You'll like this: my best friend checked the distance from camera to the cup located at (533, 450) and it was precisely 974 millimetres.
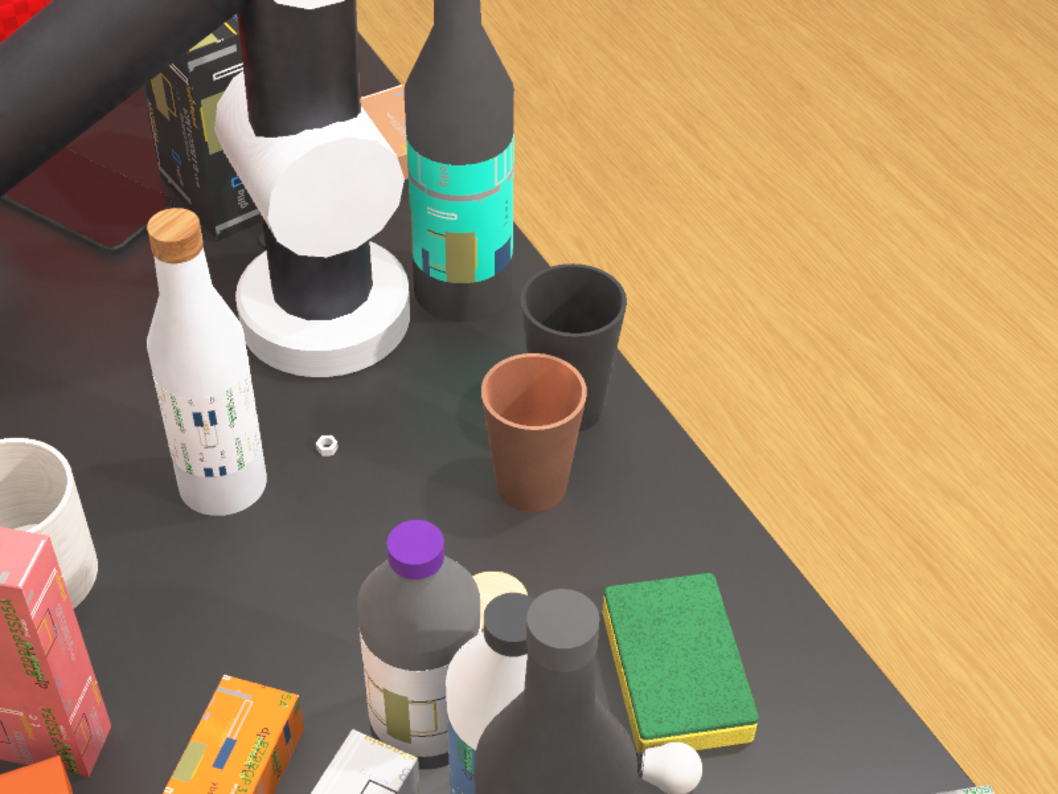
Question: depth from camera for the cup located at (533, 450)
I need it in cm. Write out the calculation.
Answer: Depth = 97.4 cm (from the question)
So the depth is 97.4 cm.
